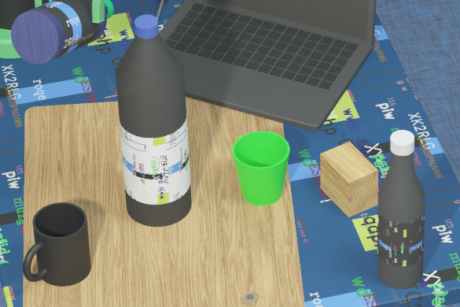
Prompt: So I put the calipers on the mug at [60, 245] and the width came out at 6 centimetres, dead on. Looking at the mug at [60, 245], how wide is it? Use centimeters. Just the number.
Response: 6

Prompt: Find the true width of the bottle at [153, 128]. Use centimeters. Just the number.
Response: 8

